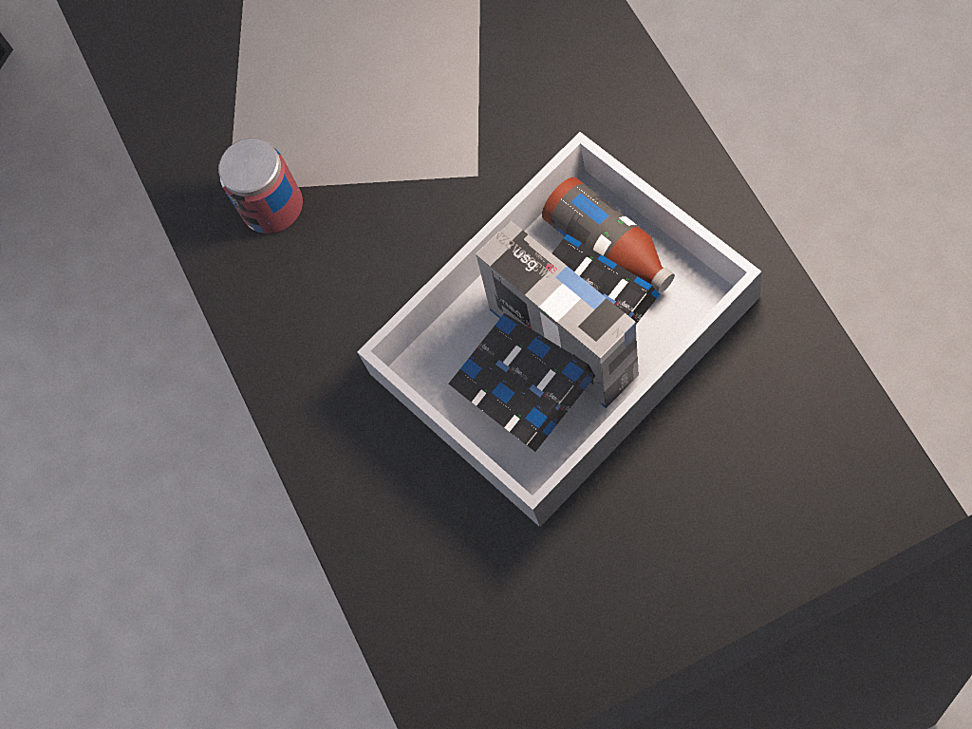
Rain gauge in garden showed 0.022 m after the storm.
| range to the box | 1.8 m |
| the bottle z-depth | 2 m |
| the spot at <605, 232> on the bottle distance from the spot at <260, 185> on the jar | 0.4 m |
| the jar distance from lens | 2 m |
